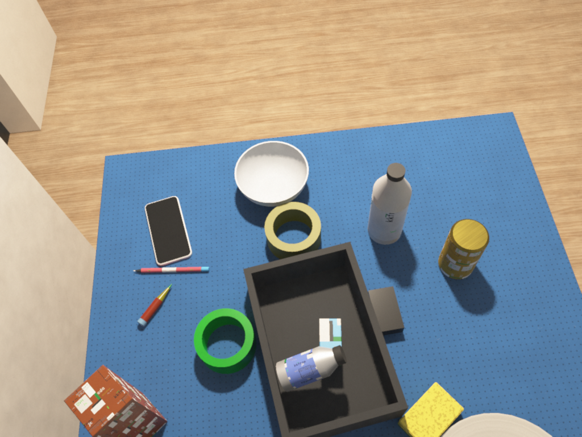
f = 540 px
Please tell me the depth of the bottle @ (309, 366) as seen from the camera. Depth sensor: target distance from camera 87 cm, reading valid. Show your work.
Distance from the camera ≈ 87.0 cm (from the question)
No estimate is needed, so the answer is 87.0 cm.
